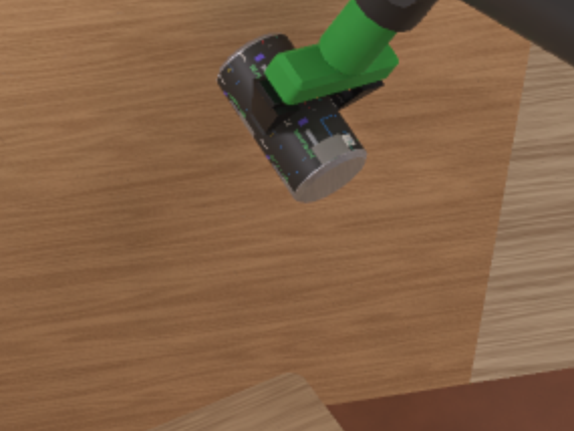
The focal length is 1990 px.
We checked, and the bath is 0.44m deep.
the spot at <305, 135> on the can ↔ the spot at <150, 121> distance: 0.18m.
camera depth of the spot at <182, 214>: 1.72m.
